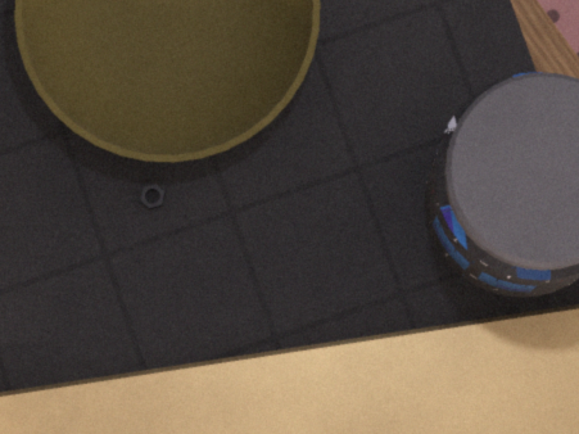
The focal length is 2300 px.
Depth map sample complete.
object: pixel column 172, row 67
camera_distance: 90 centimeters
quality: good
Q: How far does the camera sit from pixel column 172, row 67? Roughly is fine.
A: 90 centimeters.
